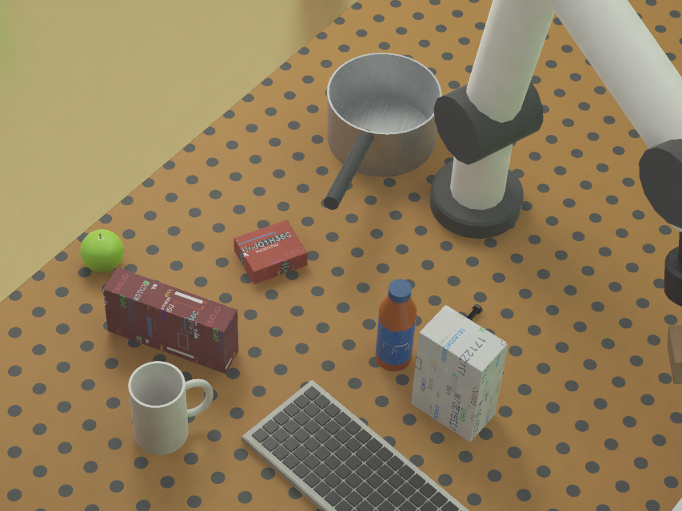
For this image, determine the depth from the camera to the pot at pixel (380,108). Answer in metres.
2.56 meters

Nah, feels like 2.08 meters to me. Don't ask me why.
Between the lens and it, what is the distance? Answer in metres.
2.56 meters

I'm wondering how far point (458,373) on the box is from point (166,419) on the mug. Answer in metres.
0.37 meters

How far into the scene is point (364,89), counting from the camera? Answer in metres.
2.55 meters

